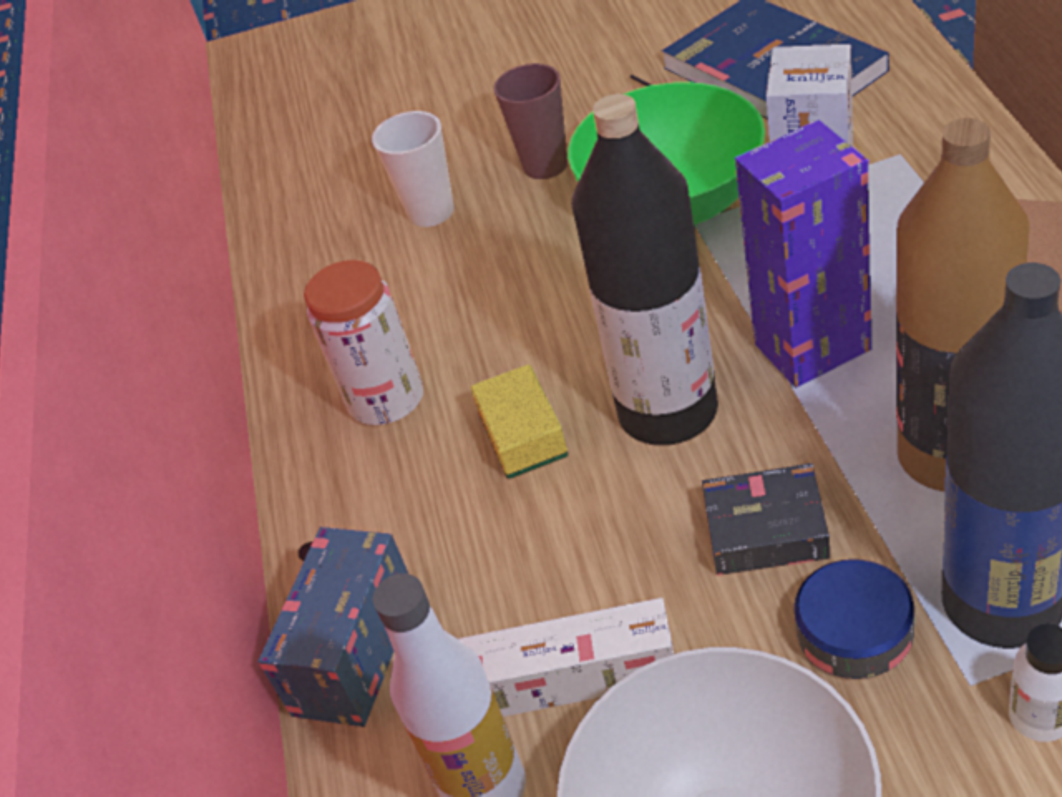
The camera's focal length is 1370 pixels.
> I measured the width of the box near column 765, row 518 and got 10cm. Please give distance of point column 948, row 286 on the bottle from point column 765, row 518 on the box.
27cm.
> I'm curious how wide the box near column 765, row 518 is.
10cm.
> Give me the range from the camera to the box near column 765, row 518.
121cm.
